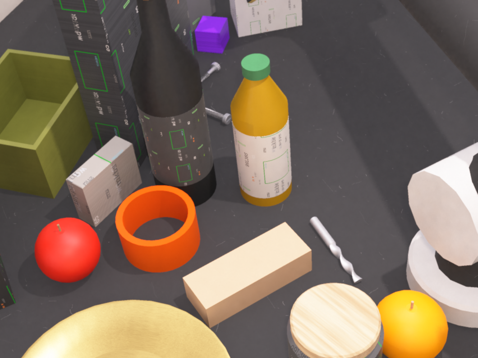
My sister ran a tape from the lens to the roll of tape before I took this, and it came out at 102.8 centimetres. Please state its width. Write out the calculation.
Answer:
Distance from the camera ≈ 102.8 cm (given)
Edges: (120, 238), (196, 219)
Size in the image = √((196 - 120)² + (238 - 219)²) = 78 px
Focal length ≈ 770 px
Real size = distance from the camera · size in the image / focal length = 102.8 · 78 / 770 = 10.4 cm
